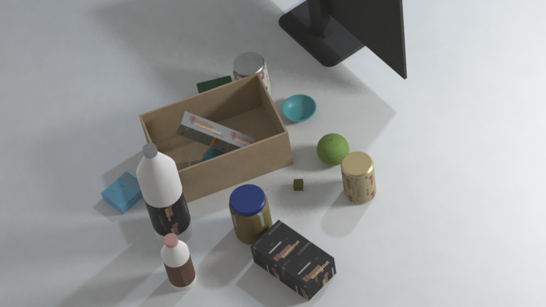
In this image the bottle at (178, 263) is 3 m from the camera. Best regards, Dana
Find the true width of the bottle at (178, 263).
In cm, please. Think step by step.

Depth ≈ 300.0 cm, as given
Edges: (164, 265), (190, 257)
Span in pixels = √((190 − 164)² + (265 − 257)²) = 27 px
Focal length ≈ 1390 px
Actual span = depth × span in pixels / focal length = 300.0 × 27 / 1390 = 5.8 cm
